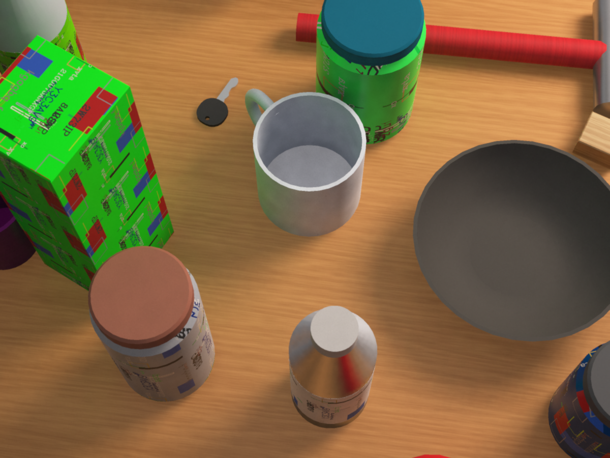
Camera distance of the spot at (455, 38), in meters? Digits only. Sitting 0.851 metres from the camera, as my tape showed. 0.851
